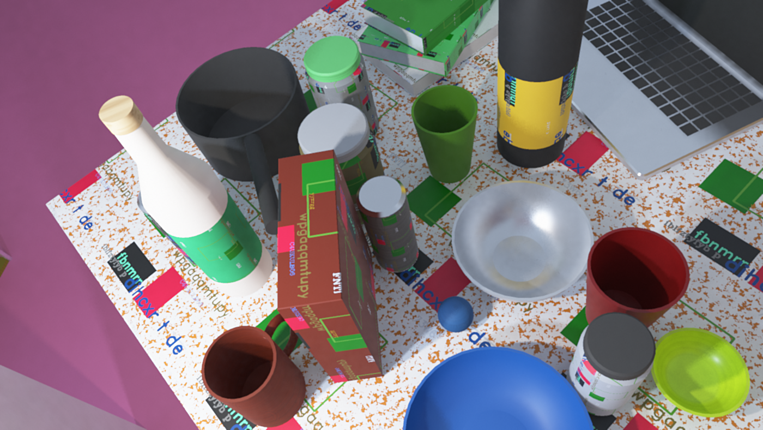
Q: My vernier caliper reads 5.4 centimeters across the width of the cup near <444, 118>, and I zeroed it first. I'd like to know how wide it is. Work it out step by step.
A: Actual size ≈ 5.4 cm, as given
So the width is 5.4 cm.
